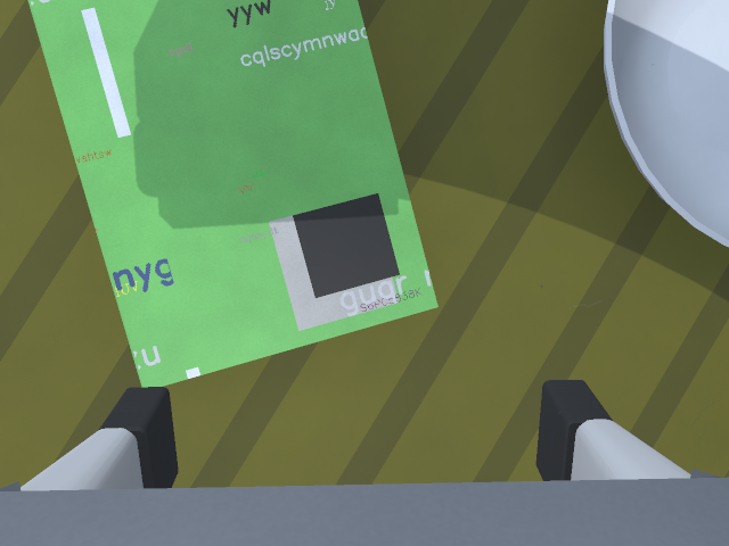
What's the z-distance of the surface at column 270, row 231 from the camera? Depth: 27cm.
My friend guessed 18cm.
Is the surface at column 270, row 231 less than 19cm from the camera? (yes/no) no
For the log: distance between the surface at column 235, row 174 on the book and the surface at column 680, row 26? Roughly 24cm.
